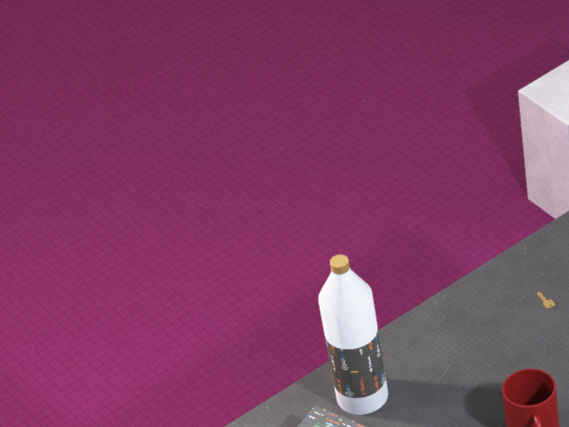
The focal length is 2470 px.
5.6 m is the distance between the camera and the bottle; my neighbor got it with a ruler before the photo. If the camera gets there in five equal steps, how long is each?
1.12 m
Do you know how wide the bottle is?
0.12 m
